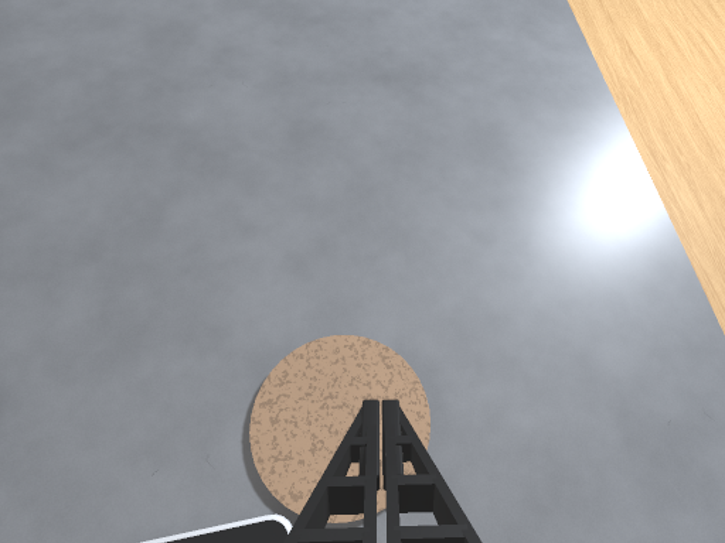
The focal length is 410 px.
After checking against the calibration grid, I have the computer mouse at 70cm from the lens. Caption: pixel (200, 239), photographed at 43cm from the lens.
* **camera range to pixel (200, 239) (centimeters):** 43
